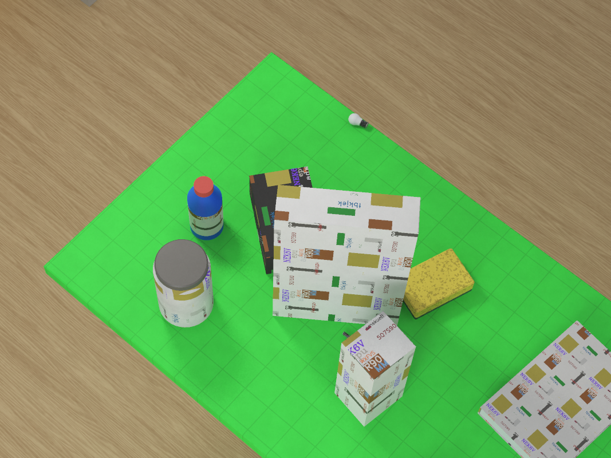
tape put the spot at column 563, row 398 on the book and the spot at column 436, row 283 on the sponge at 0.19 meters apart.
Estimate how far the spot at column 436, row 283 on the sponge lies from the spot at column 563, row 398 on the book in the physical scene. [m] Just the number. 0.19
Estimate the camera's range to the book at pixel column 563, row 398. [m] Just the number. 1.46
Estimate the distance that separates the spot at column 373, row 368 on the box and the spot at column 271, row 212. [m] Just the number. 0.27
